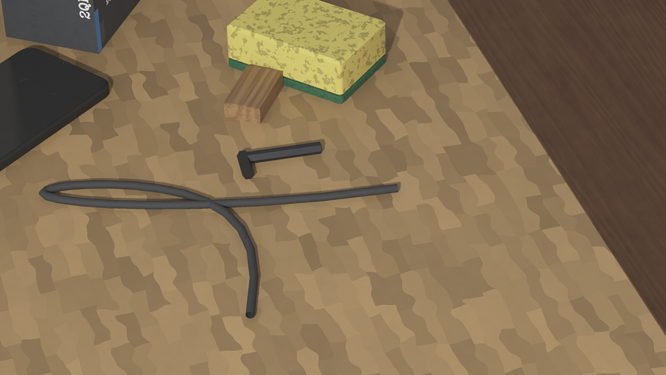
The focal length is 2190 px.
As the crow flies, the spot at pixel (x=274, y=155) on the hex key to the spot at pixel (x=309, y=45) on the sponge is 0.08 meters.
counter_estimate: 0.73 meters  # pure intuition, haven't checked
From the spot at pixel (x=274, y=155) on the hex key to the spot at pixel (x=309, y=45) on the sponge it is 0.08 meters.
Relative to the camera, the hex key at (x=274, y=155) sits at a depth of 1.32 meters.
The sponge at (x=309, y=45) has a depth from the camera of 1.37 meters.
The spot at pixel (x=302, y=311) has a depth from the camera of 1.22 meters.
